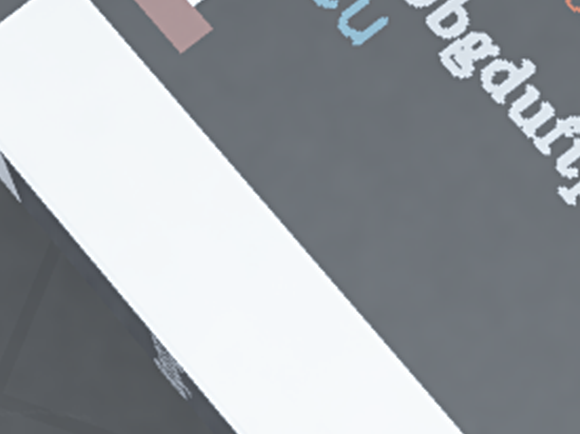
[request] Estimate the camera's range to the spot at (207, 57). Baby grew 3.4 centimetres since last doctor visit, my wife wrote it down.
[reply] 48.6 centimetres
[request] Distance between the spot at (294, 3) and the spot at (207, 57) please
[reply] 1.3 centimetres
